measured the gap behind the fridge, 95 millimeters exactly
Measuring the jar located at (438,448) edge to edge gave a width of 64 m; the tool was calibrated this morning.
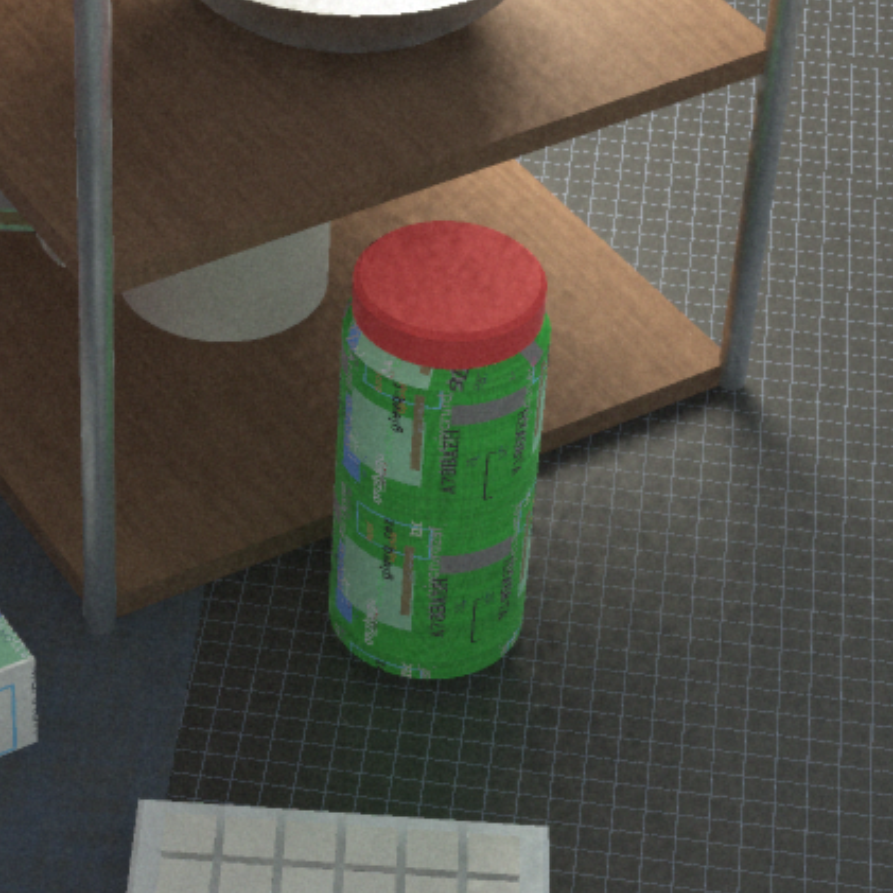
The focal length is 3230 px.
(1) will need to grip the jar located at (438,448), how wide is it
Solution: Roughly 64 millimeters. The 64 m figure must have the wrong number or unit.
